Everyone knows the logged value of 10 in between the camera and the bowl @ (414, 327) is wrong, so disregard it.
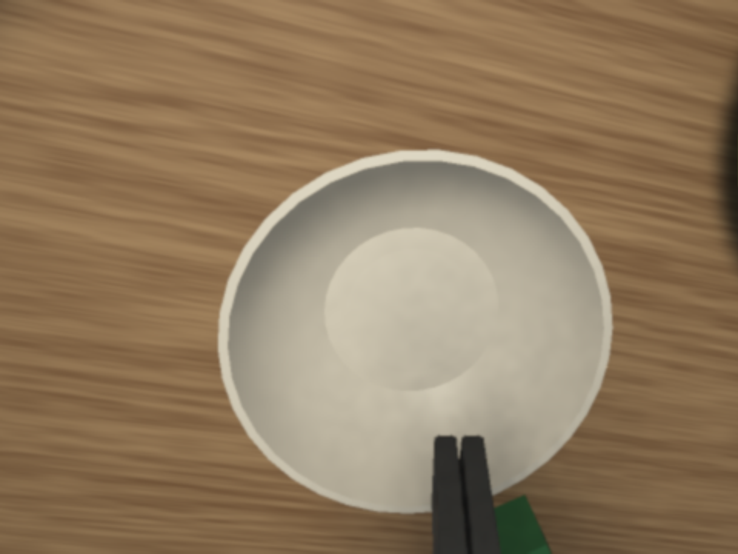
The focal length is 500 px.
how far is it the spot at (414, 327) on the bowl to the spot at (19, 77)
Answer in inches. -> Approx. 6 in
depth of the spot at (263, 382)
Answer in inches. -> Approx. 7 in
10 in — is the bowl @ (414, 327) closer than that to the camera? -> Yes
